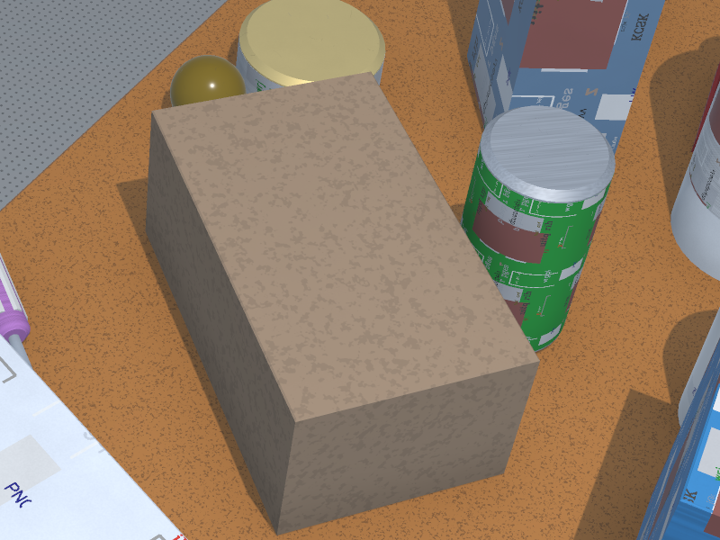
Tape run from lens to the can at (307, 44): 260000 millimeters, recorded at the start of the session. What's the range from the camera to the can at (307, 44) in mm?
I think there's been a mix-up: it looks like 996 millimeters, not 260000 millimeters.
